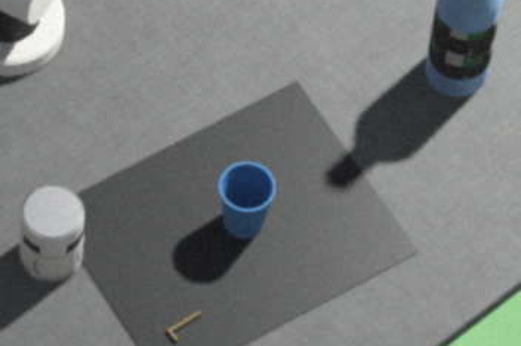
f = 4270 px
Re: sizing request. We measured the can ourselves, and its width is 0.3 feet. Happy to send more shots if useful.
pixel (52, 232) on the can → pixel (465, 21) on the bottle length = 2.3 feet
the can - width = 0.3 feet
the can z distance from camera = 21.1 feet
